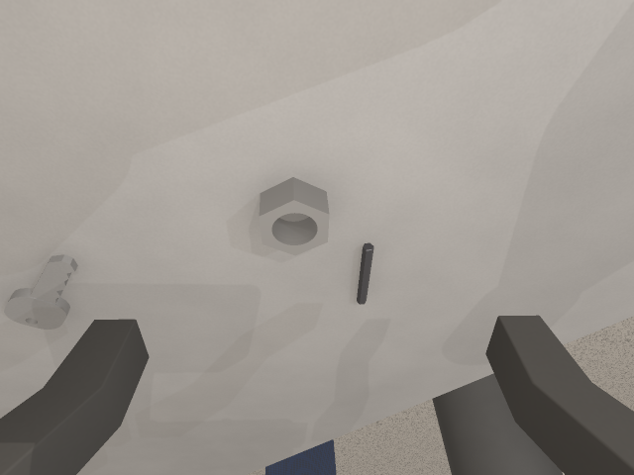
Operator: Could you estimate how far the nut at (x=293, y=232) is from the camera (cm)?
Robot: 12.6
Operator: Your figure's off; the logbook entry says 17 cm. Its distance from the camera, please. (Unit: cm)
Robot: 17
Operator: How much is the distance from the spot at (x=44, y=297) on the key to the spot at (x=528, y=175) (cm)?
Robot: 21.9
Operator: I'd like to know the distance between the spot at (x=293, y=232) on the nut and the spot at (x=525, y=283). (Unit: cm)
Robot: 13
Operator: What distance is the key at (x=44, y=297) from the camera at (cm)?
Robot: 19.3
